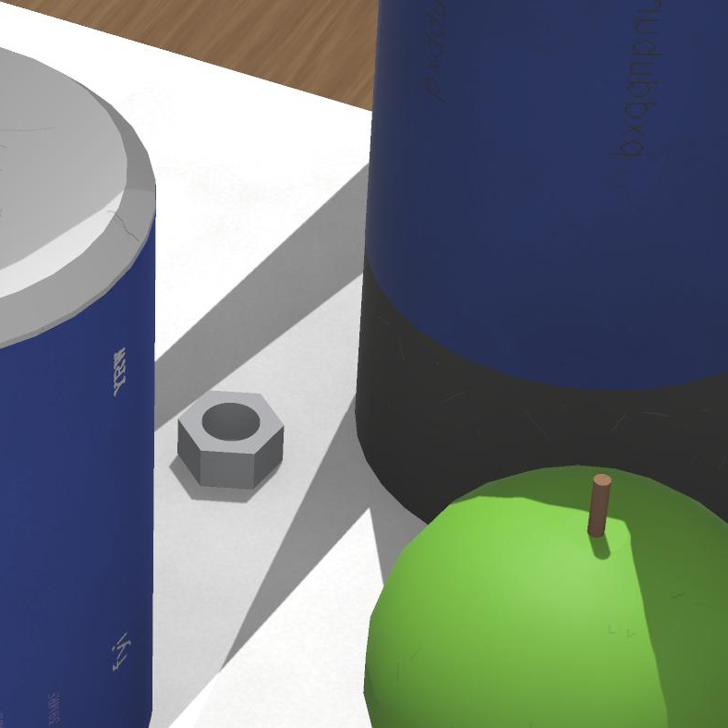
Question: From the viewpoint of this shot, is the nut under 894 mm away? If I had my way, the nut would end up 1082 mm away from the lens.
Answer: yes

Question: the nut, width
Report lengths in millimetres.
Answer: I'd put it at 18 mm.

